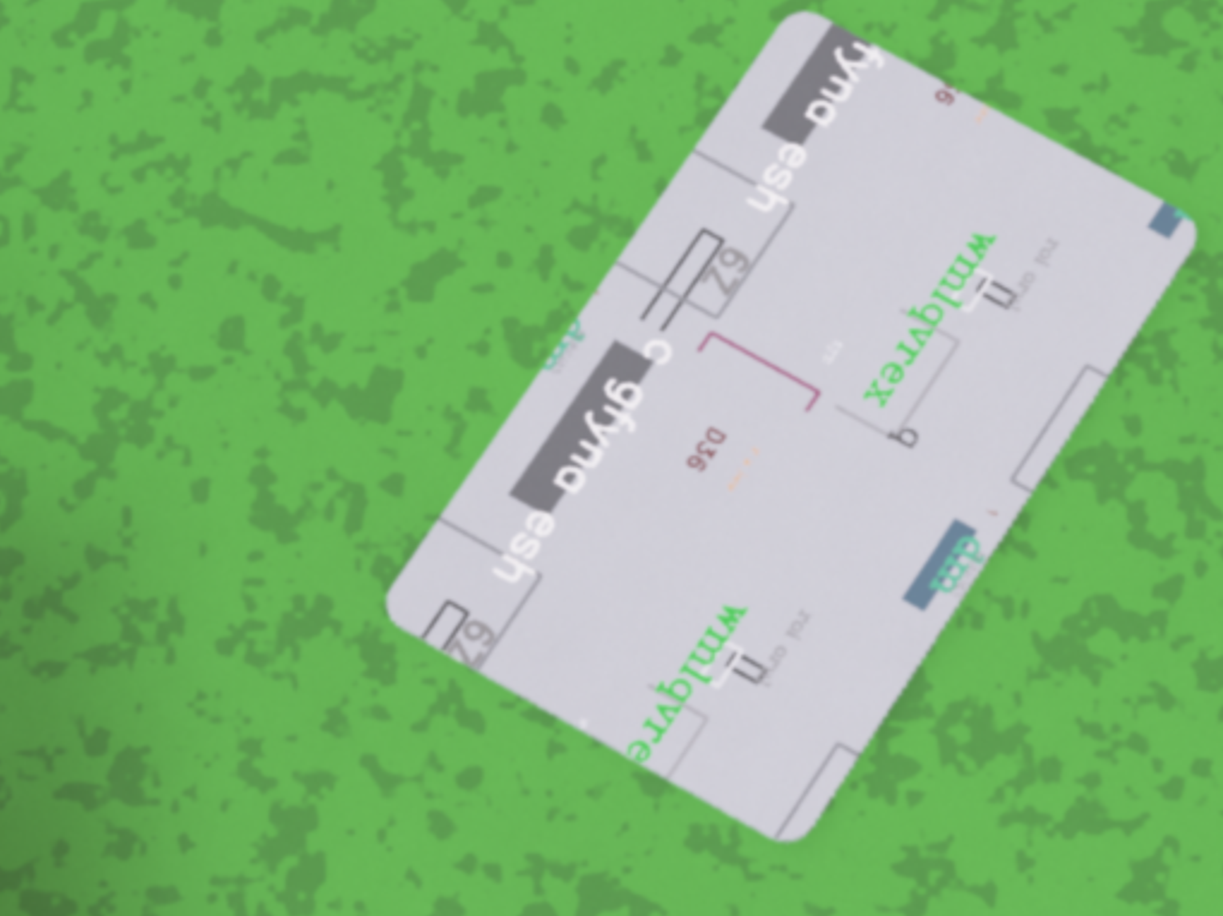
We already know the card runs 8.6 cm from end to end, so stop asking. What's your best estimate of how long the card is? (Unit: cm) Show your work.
Actual span = 8.6 cm (your figure)
So the length is 8.6 cm.
